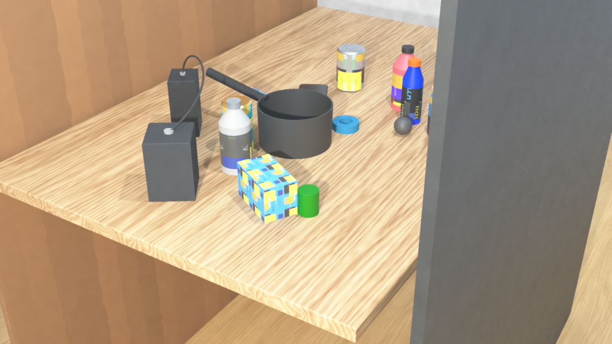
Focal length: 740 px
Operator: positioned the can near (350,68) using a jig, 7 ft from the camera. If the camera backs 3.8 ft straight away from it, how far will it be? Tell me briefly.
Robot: That would be 10.8 ft.
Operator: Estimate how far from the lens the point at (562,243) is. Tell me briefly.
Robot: The point at (562,243) is at a depth of 7.3 ft.
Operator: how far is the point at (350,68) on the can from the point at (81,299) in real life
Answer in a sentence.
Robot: The vector from the point at (350,68) on the can to the point at (81,299) has a length of 3.5 ft.
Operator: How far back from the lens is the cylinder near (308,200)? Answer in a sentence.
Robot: Measured from the camera, the cylinder near (308,200) is 5.2 ft away.
